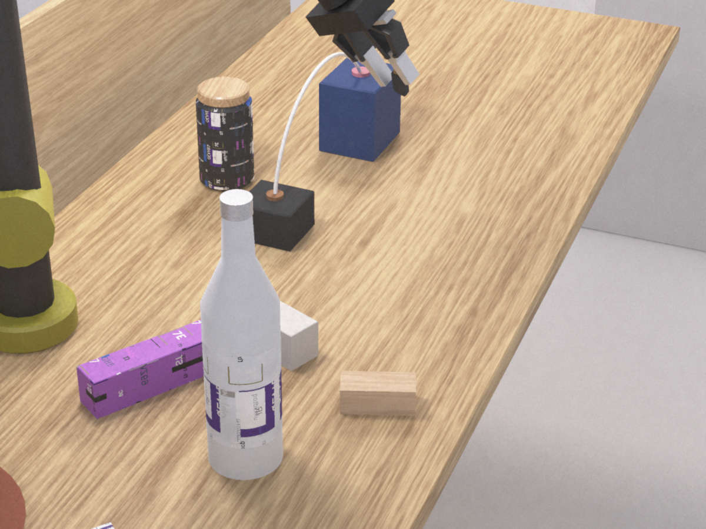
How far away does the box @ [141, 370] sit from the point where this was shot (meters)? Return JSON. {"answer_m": 1.53}
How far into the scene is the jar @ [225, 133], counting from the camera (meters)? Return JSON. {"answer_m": 1.9}
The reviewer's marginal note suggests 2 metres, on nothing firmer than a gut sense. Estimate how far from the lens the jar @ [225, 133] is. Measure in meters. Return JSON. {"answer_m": 1.9}
